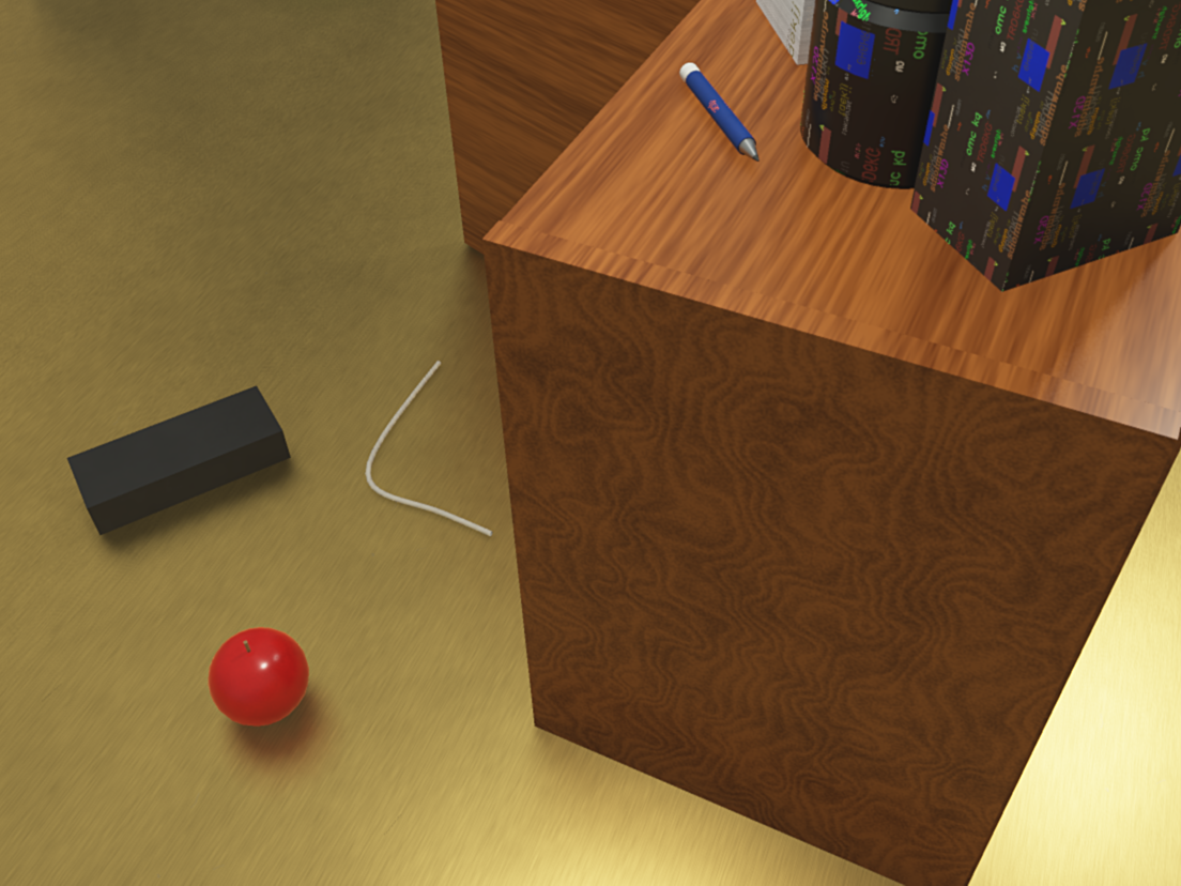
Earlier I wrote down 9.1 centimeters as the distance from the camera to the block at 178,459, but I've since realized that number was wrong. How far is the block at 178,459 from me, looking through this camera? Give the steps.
Real size ≈ 15.5 cm
Edges: (83, 496), (275, 419)
Size in pixels = √((275 − 83)² + (496 − 419)²) = 207 px
Focal length ≈ 1180 px
Depth = focal length × real size ÷ size in pixels = 1180 × 15.5 ÷ 207 = 88.4 cm
